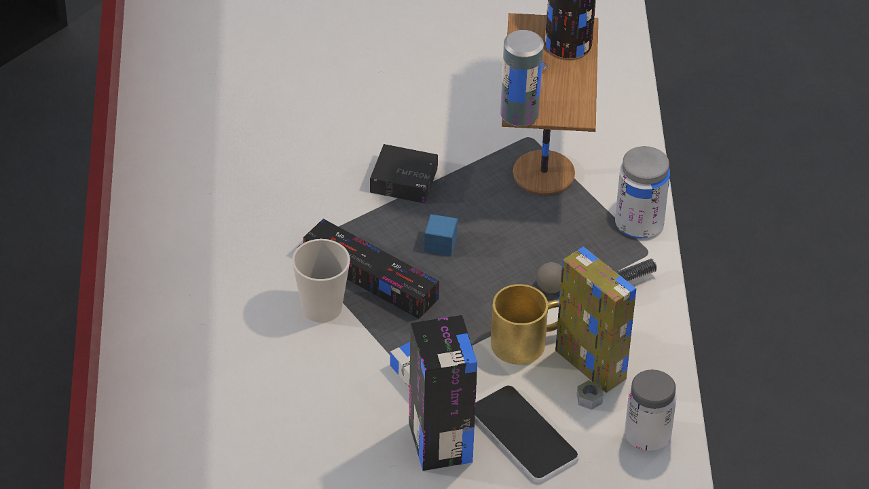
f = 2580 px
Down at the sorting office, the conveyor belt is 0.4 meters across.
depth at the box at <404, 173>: 3.7 meters
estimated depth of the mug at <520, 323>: 3.4 meters
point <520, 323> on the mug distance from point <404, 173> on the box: 0.4 meters
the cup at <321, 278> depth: 3.5 meters
